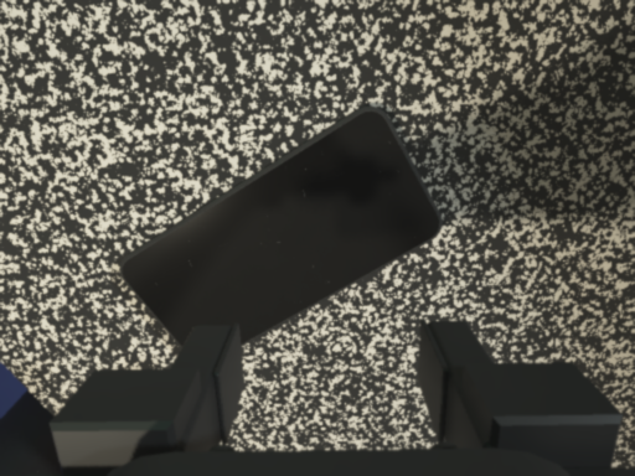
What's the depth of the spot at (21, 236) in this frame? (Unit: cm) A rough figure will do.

21 cm.

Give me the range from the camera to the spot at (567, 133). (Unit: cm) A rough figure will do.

20 cm.

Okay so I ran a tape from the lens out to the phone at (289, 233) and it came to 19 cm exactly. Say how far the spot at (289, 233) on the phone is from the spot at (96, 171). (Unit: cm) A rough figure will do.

9 cm.

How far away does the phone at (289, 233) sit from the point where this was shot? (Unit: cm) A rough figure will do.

19 cm.

